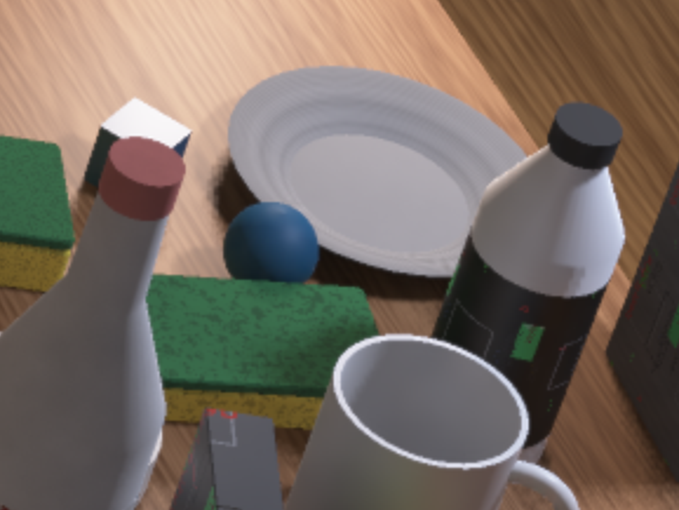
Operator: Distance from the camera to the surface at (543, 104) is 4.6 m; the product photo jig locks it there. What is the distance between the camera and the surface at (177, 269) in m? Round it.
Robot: 3.1 m
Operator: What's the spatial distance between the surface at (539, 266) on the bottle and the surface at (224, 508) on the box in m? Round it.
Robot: 0.2 m
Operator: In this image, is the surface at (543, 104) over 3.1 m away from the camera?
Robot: Yes
